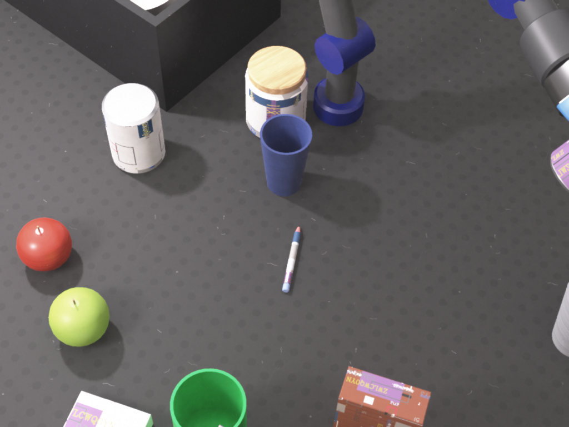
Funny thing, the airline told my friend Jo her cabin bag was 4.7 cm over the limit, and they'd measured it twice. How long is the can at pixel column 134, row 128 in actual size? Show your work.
Depth: about 122.1 cm
Endpoints: (125, 84), (144, 172)
Apparent size = sqrt((144 - 125)^2 + (172 - 84)^2) = 90 px
Focal length: about 910 px
True size = depth * apparent size / focal length = 122.1 * 90 / 910 = 12.1 cm
